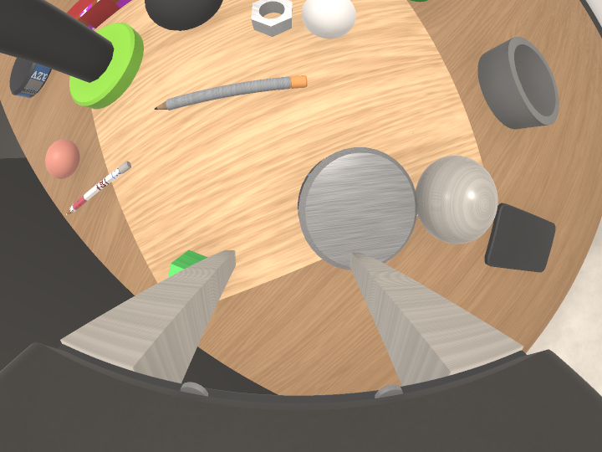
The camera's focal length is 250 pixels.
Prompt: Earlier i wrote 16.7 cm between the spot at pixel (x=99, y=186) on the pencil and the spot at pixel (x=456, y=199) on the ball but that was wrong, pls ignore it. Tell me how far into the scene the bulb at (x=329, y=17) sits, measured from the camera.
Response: 12.8 cm

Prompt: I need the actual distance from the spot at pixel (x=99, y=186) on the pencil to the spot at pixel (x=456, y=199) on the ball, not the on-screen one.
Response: 28.7 cm

